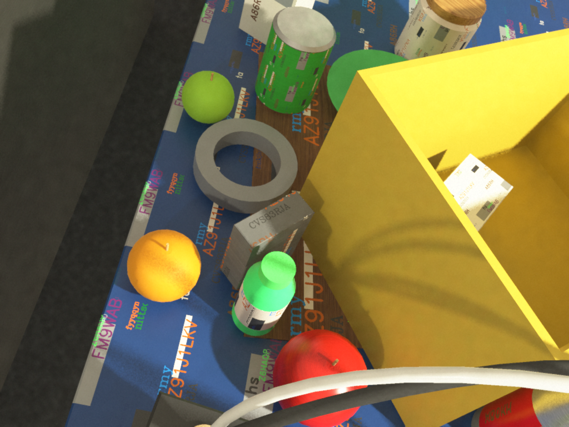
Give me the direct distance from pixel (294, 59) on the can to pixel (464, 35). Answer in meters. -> 0.258 metres
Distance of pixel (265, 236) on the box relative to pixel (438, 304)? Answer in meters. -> 0.16 metres
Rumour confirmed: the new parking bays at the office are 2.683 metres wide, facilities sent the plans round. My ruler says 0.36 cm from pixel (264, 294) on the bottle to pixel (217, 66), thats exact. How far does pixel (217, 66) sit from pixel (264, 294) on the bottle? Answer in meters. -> 0.36 cm can't be right. It looks like about 0.362 metres.
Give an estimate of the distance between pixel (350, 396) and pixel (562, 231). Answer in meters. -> 0.552 metres
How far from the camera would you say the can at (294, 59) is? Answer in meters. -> 0.64 metres
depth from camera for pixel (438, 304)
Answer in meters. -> 0.45 metres
